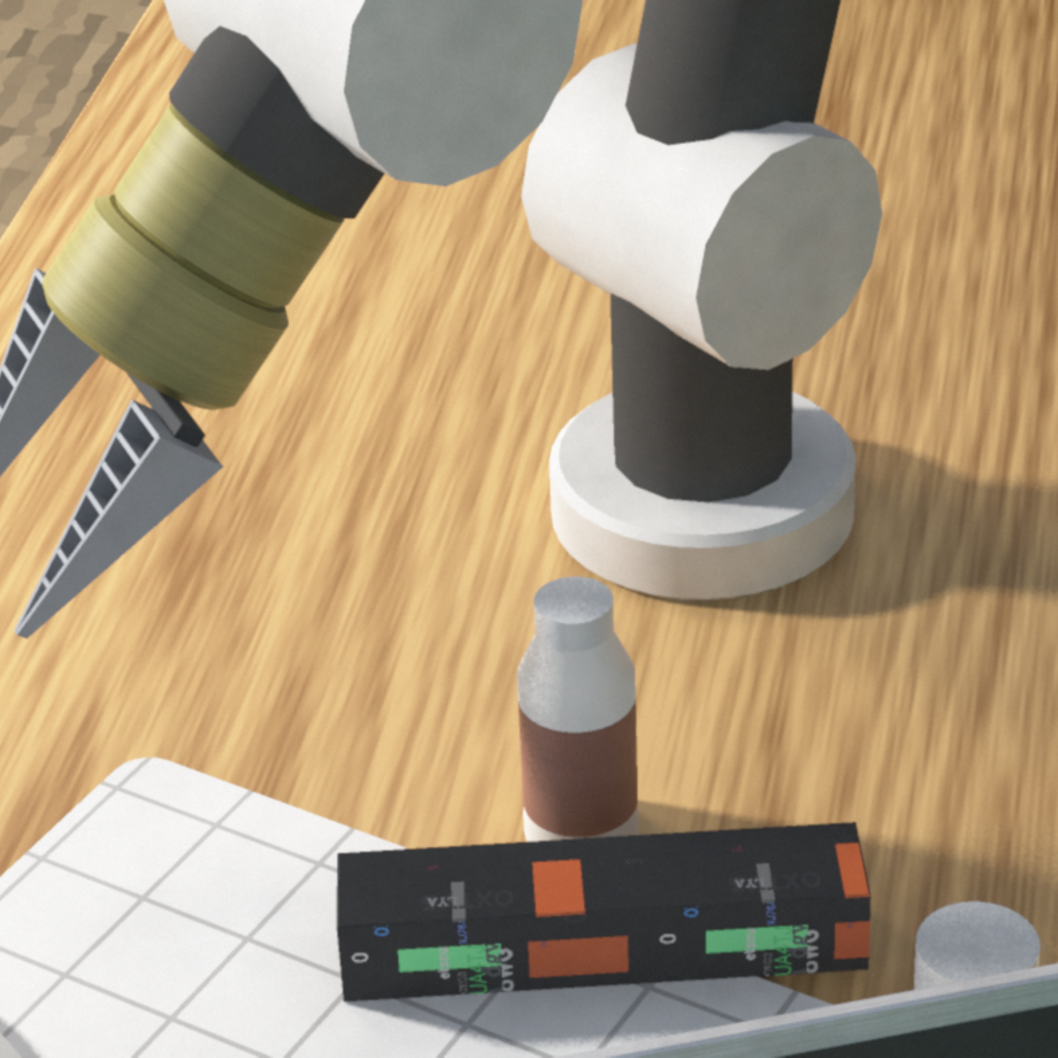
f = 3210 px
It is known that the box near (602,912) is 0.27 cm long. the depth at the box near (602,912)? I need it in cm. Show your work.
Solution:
0.27 cm can't be right, so I'll go by the picture.
Actual size ≈ 19.5 cm
Edge pixels: (338, 927), (870, 894)
Size in pixels = √((870 - 338)² + (927 - 894)²) = 533 px
Depth = focal length × actual size / size in pixels = 3210 × 19.5 / 533 = 117.4 cm
